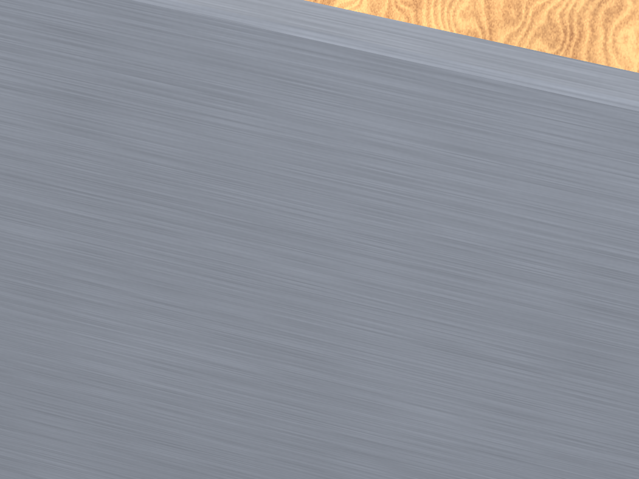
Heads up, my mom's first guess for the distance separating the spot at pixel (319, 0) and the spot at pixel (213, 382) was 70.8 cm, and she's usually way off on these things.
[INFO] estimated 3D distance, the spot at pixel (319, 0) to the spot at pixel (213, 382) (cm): 57.4
